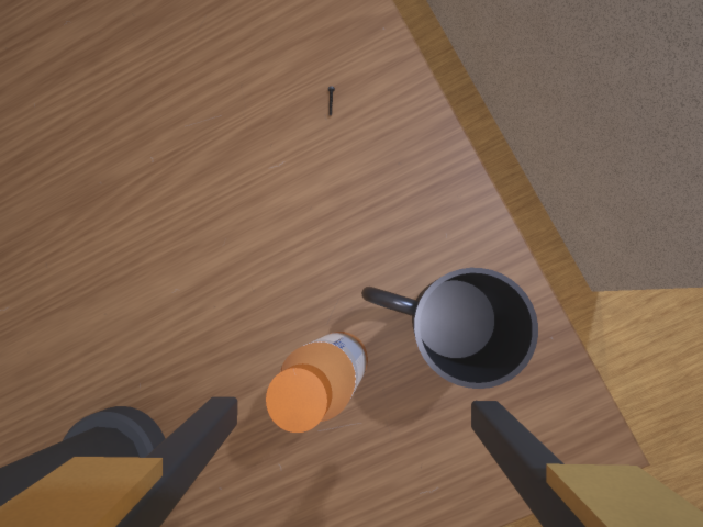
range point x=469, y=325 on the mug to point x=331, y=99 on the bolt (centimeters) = 22
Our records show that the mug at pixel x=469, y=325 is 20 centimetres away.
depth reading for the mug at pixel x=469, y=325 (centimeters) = 20
